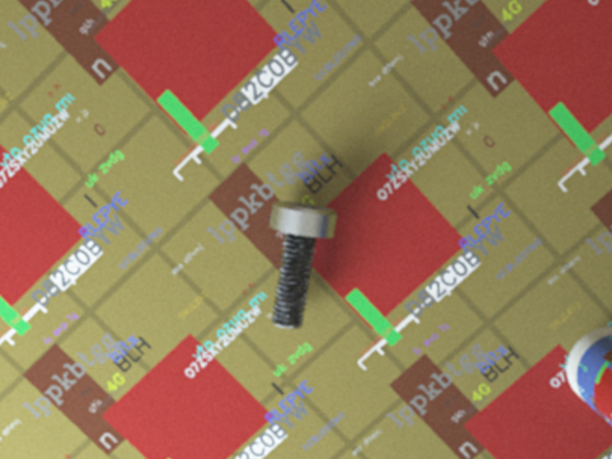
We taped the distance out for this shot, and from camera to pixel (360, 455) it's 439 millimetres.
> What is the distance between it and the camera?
439 millimetres.
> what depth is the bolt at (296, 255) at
~395 millimetres.
